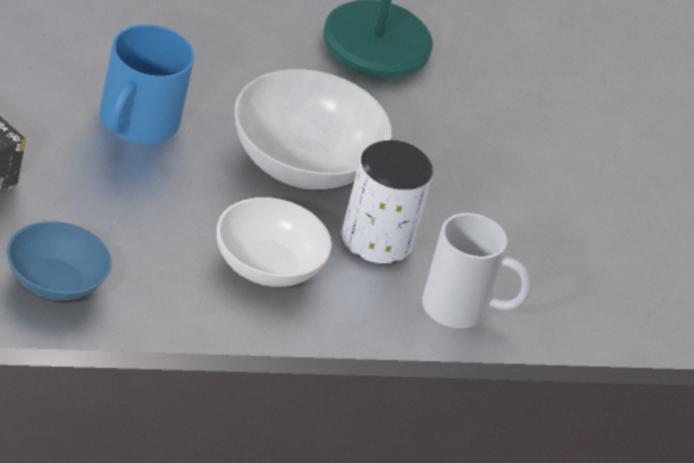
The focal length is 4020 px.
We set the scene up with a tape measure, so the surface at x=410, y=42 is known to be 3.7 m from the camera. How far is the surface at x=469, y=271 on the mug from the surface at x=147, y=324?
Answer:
approximately 0.28 m
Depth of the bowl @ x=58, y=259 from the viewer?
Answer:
approximately 3.41 m
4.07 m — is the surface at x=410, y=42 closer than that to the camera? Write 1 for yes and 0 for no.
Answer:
1
